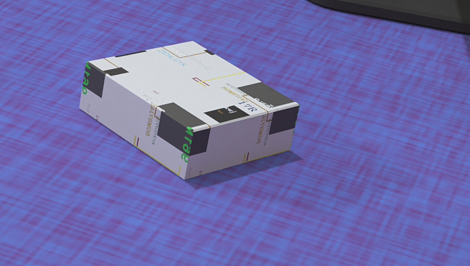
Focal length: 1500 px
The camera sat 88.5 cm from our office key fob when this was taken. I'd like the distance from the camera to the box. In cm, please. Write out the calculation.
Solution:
Real size ≈ 9.7 cm
Edge pixels: (102, 58), (266, 156)
Apparent size = sqrt((266 - 102)^2 + (156 - 58)^2) = 191 px
Distance from the camera = focal length * real size / apparent size = 1500 * 9.7 / 191 = 76.2 cm
